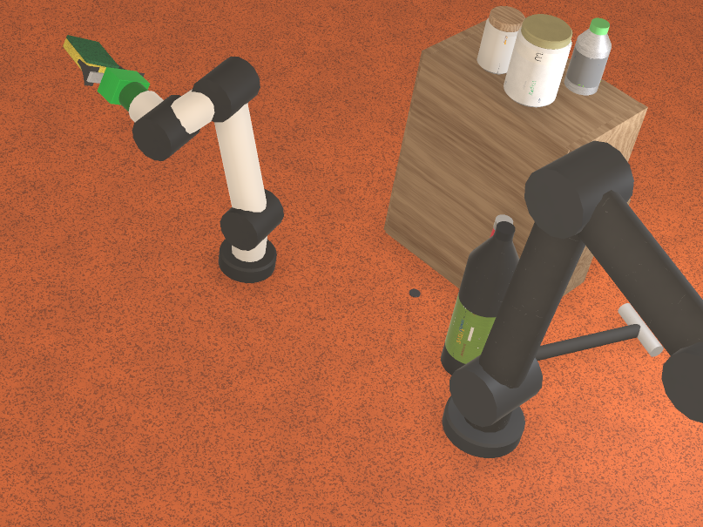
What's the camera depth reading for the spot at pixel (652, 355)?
235 cm
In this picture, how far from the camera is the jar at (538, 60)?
209 cm
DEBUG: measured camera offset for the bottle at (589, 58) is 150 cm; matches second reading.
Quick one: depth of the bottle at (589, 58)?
150 cm
